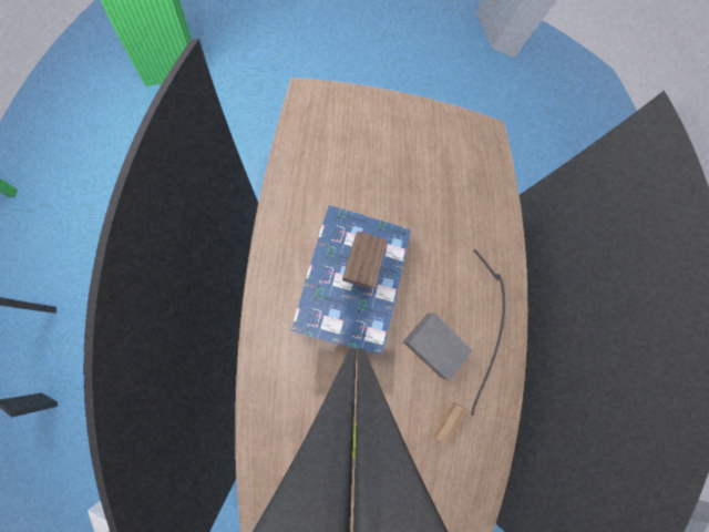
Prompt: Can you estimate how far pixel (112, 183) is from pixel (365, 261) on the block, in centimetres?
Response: I'd say 178 cm.

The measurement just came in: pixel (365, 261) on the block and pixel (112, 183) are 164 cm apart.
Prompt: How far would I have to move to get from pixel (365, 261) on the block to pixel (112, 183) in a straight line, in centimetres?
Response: Straight line: 164 cm.

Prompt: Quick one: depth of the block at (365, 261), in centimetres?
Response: The camera is 38 cm from the block at (365, 261).

